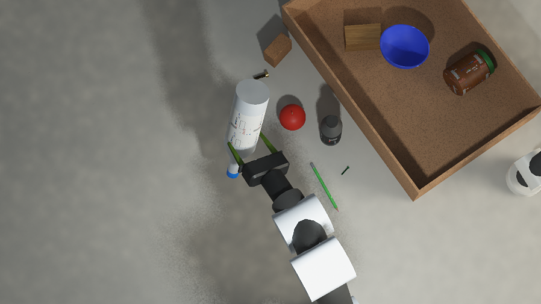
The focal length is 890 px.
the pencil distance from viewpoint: 230 centimetres
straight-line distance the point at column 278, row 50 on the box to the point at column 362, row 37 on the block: 23 centimetres
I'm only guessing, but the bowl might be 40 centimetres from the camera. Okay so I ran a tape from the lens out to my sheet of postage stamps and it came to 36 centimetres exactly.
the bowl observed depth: 238 centimetres
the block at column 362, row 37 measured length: 10 centimetres
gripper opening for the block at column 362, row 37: 7 centimetres
